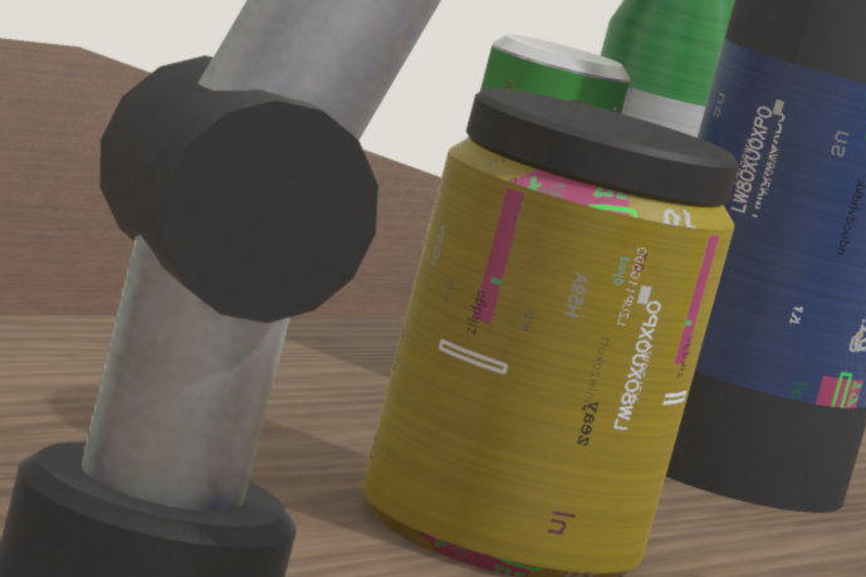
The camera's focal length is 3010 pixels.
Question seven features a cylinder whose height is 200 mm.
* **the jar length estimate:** 147 mm
